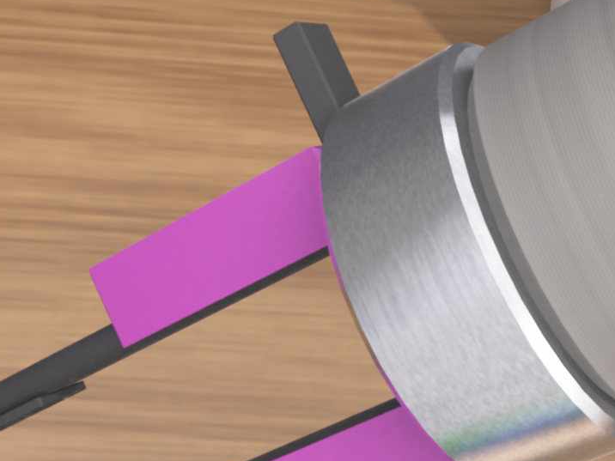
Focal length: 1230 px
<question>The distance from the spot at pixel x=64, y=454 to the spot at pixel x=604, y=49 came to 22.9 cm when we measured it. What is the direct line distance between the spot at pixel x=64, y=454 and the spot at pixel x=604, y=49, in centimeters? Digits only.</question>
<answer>22.9</answer>
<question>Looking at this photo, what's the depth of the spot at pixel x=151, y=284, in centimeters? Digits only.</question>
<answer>18.7</answer>
